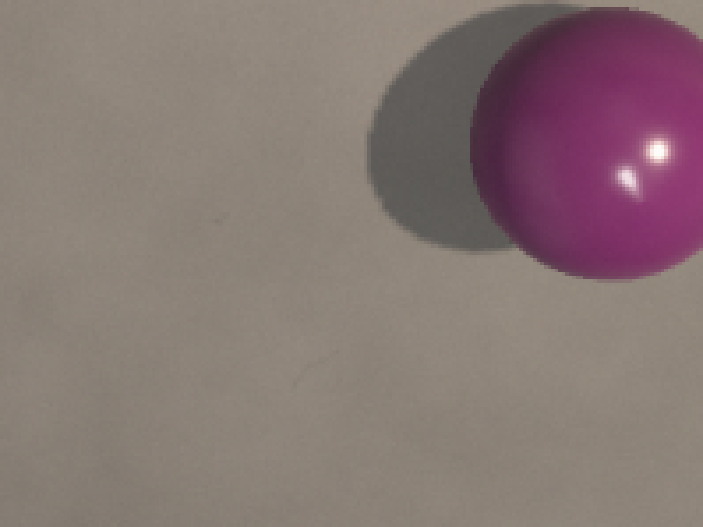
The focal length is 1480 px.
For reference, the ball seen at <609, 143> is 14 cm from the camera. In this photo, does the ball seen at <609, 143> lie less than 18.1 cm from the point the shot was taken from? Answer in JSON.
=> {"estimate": true}
